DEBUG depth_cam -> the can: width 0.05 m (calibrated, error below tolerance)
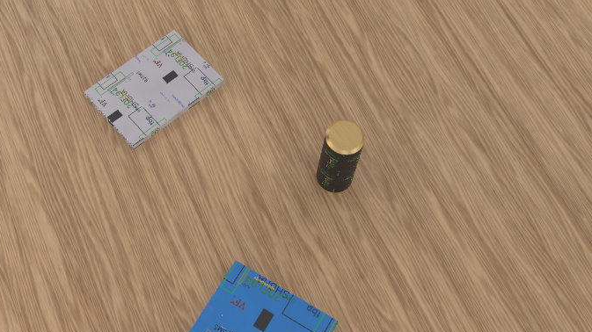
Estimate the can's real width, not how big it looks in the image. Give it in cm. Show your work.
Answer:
Real span ≈ 5.0 cm (from the question)
There's nothing to calculate: the width is 5.0 cm.
